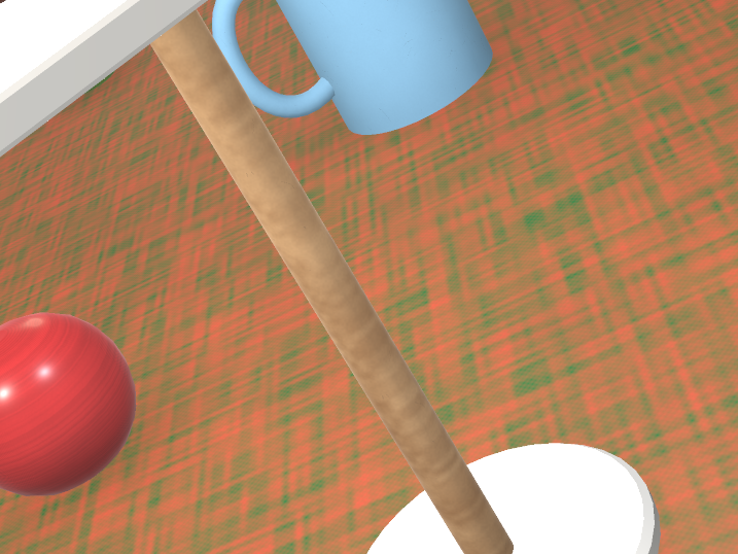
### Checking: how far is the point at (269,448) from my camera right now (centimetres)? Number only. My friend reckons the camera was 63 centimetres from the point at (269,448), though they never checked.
48.8

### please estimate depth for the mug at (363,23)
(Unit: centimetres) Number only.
62.9

